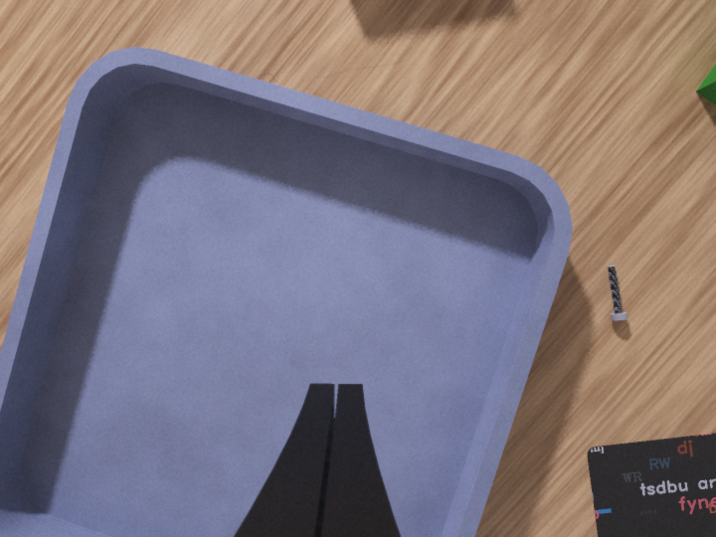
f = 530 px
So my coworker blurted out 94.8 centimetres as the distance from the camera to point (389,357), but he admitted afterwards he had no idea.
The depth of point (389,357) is 20.3 centimetres.
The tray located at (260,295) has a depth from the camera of 20.5 centimetres.
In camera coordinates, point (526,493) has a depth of 20.4 centimetres.
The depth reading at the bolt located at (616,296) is 19.5 centimetres.
